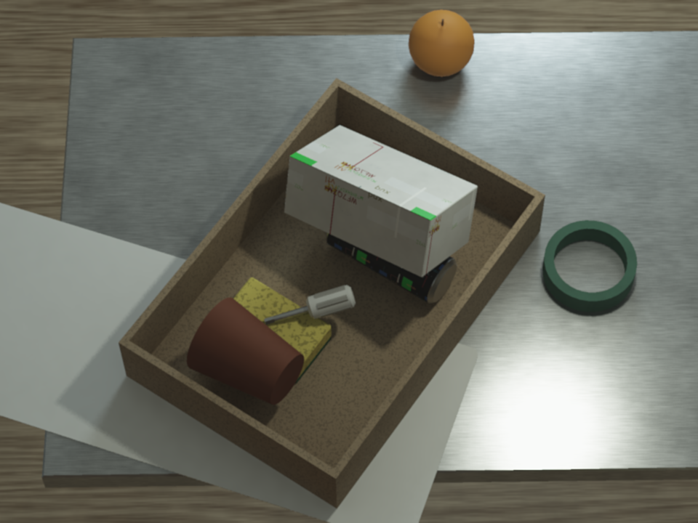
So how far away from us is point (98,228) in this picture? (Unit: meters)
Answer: 2.14 m
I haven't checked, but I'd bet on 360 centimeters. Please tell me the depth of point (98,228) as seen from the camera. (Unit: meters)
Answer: 2.14 m
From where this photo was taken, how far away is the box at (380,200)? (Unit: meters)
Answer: 1.98 m
